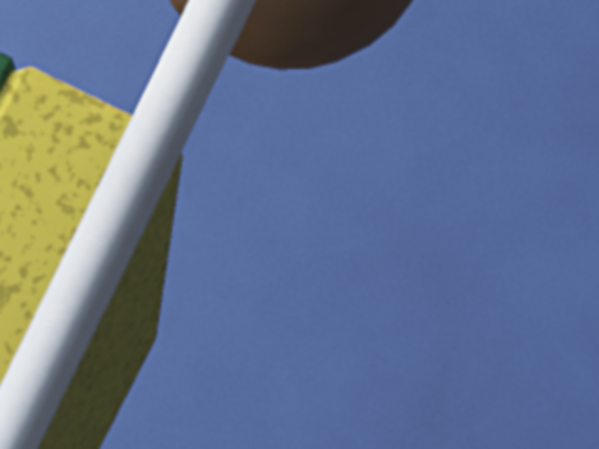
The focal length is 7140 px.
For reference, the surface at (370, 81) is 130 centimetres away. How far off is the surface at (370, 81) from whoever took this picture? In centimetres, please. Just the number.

130

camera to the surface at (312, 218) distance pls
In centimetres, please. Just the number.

129.2

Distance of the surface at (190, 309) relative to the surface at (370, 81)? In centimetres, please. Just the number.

5.4

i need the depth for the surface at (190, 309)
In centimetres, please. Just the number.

128.7

